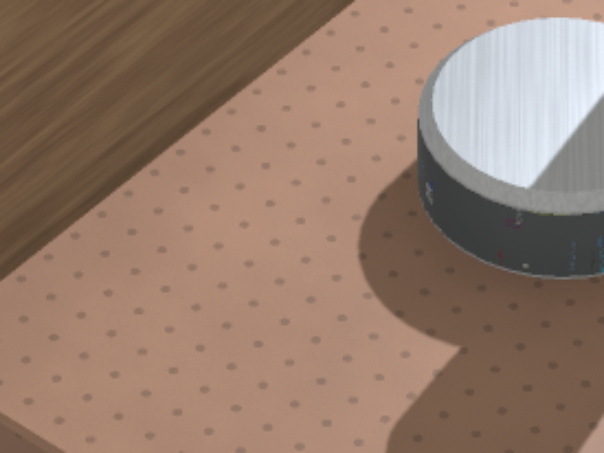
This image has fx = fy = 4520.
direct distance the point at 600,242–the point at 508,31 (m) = 0.08
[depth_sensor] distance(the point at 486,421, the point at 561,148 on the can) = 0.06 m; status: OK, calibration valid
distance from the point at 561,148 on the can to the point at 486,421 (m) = 0.06
